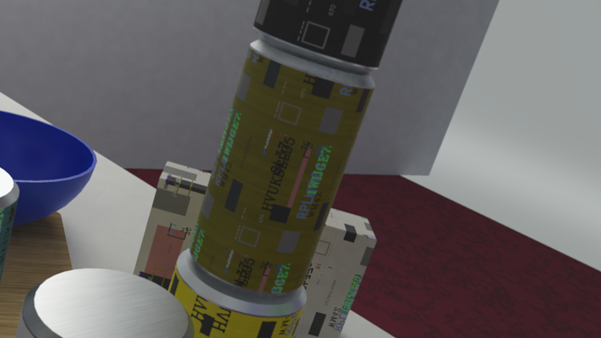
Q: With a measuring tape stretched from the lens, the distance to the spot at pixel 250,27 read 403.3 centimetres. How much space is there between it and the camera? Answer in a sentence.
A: The camera is separated from the spot at pixel 250,27 by 403.3 centimetres.
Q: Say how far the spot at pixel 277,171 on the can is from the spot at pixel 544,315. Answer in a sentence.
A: The vector from the spot at pixel 277,171 on the can to the spot at pixel 544,315 has a length of 382.3 centimetres.
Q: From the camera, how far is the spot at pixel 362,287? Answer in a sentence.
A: The range from the camera to the spot at pixel 362,287 is 334.3 centimetres.
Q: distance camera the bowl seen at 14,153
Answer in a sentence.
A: The camera is separated from the bowl seen at 14,153 by 70.6 centimetres.
